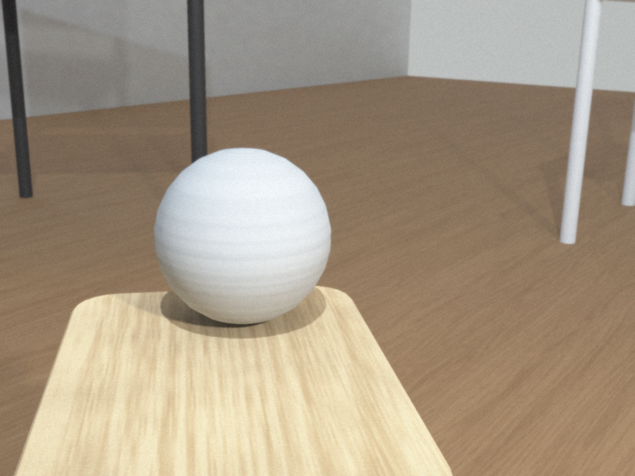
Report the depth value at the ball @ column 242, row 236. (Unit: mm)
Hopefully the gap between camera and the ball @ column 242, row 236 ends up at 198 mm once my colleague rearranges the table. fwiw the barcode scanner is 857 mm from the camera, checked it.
Approx. 266 mm
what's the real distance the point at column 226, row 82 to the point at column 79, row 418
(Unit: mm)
Approx. 3632 mm
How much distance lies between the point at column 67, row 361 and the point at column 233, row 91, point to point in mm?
Approx. 3628 mm
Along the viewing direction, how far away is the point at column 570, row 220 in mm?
Approx. 1433 mm
